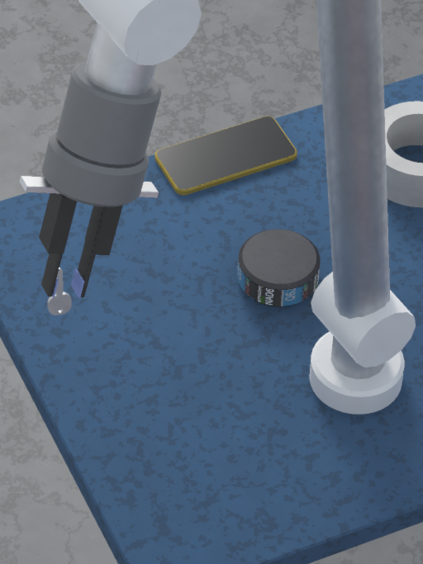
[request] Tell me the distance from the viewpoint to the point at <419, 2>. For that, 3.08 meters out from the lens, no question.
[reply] 3.08 meters
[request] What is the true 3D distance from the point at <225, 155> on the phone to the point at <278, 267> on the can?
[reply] 0.16 meters
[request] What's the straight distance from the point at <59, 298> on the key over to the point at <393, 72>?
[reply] 1.49 meters
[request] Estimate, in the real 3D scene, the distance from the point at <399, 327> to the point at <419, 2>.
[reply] 1.38 meters
